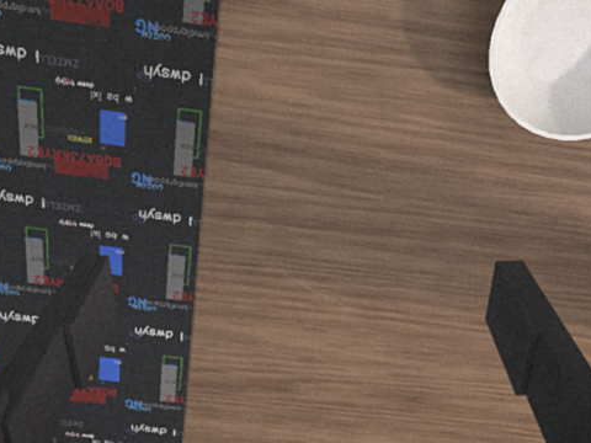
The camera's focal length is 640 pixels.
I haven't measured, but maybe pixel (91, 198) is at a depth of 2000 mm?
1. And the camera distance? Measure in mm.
approx. 1410 mm
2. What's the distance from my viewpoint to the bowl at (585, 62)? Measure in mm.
approx. 411 mm
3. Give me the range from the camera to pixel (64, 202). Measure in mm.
approx. 1414 mm
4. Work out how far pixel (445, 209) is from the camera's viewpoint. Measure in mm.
approx. 464 mm
